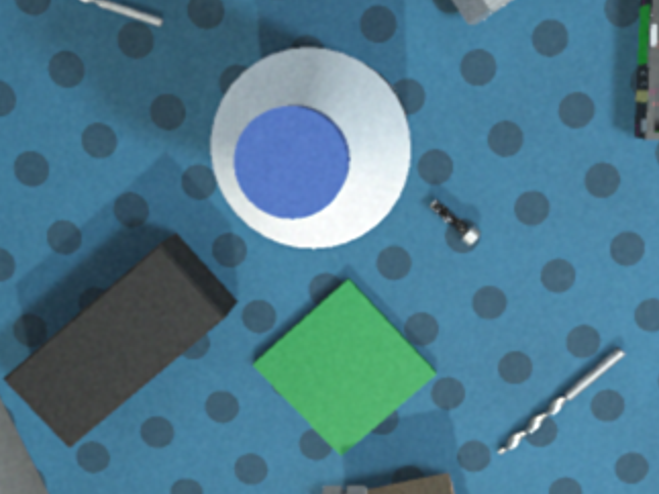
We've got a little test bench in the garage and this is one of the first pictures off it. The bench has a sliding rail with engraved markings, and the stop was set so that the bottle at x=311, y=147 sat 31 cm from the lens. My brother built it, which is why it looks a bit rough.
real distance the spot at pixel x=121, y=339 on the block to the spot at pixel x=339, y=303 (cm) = 13
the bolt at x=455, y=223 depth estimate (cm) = 53
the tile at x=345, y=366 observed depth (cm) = 55
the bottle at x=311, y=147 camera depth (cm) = 31
